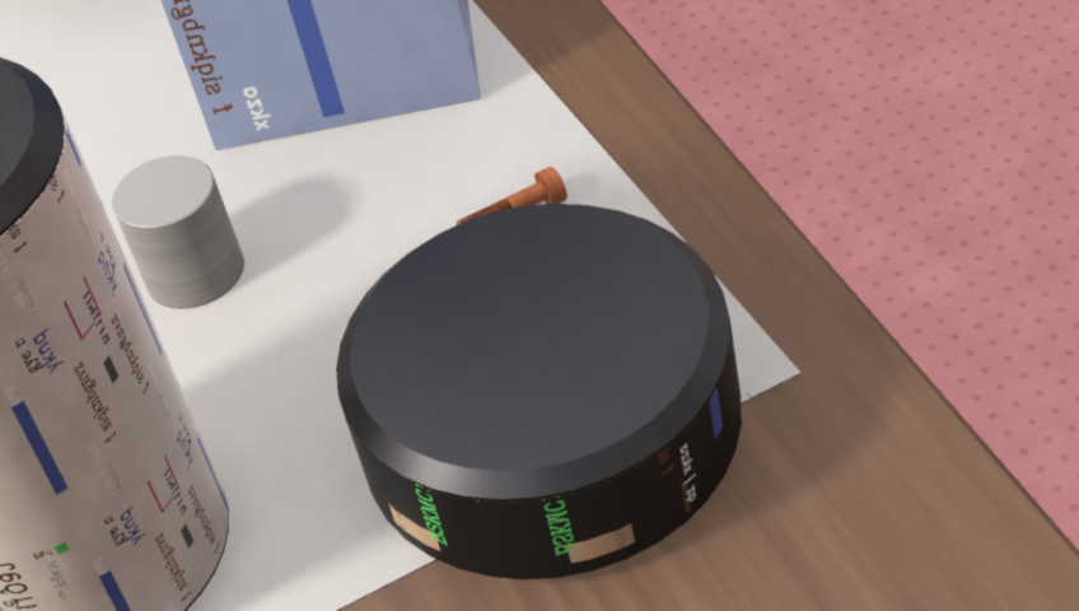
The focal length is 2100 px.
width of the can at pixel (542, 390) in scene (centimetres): 8.2
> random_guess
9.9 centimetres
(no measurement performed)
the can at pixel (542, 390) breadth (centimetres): 8.2
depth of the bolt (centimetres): 51.7
